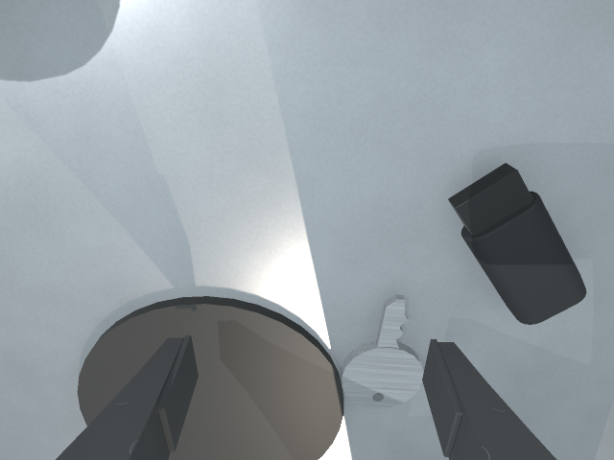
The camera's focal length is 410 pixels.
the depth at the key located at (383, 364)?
134 millimetres.
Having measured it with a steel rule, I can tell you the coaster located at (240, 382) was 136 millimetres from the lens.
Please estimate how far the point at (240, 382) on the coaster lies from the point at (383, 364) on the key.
48 millimetres.
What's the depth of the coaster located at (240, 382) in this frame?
136 millimetres.
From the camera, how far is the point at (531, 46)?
96 millimetres.
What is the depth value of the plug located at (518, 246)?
107 millimetres.
